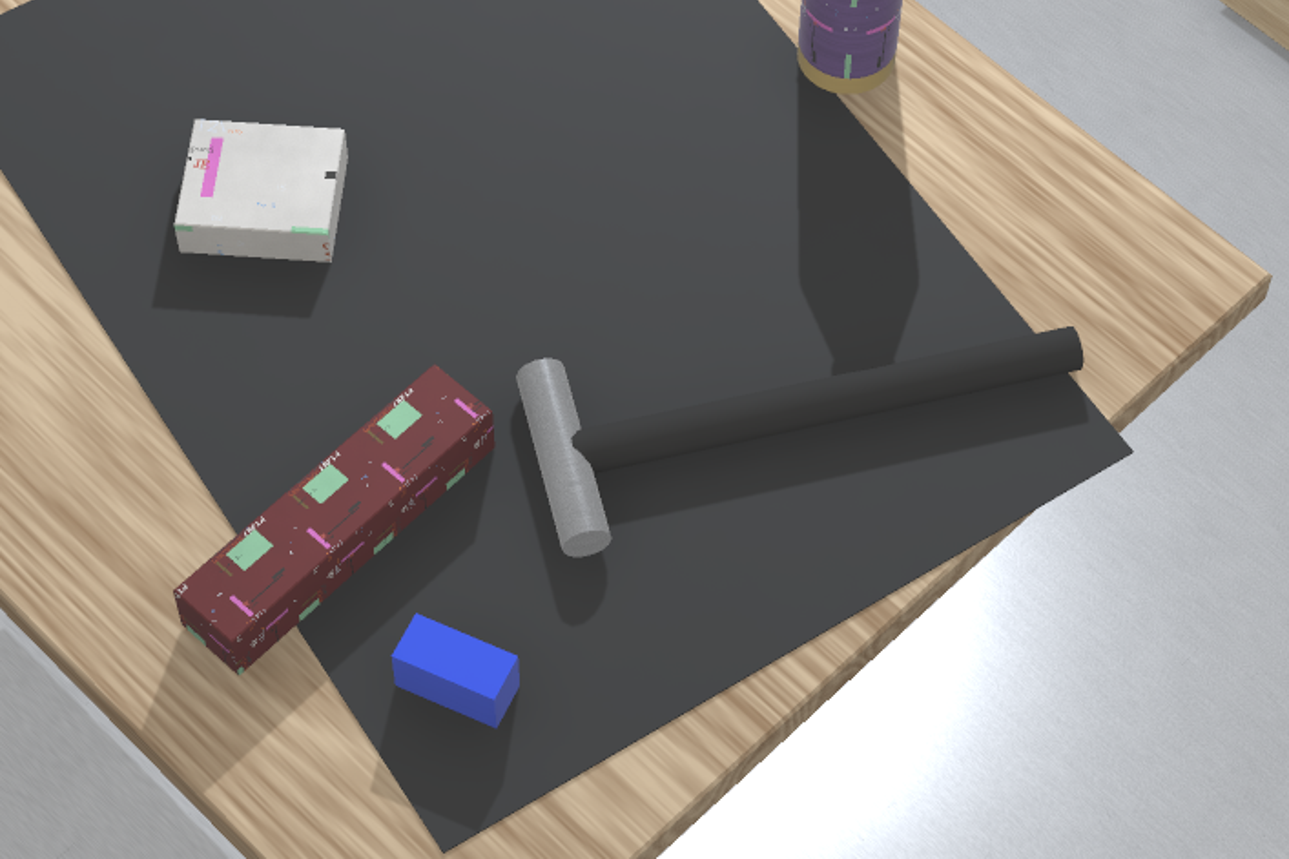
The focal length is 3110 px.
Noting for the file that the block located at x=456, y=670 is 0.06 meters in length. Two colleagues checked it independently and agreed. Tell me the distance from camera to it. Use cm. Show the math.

Real span = 6.0 cm (as stated)
Endpoints: (398, 646), (513, 695)
Span in pixels = √((513 − 398)² + (695 − 646)²) = 125 px
Distance from the camera = focal length × real span / span in pixels = 3110 × 6.0 / 125 = 149.3 cm
